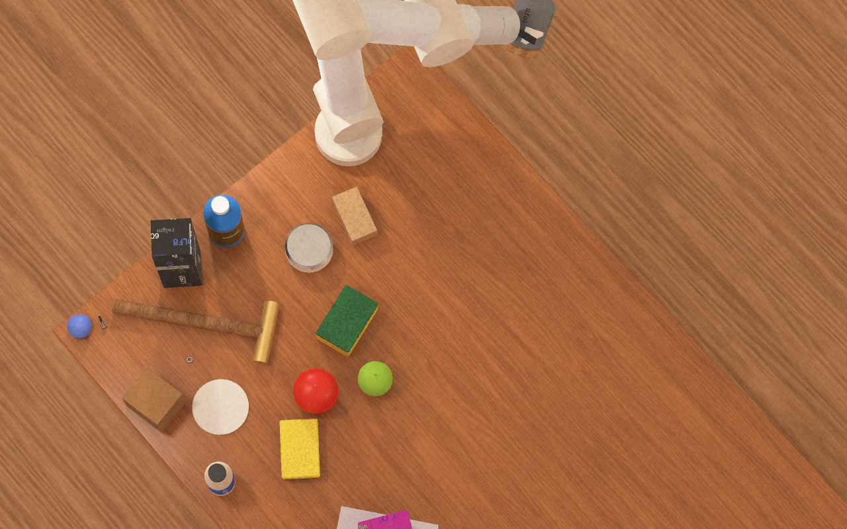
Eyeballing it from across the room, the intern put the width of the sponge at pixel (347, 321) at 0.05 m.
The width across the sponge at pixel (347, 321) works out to 0.07 m.
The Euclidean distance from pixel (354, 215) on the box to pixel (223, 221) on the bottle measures 0.25 m.
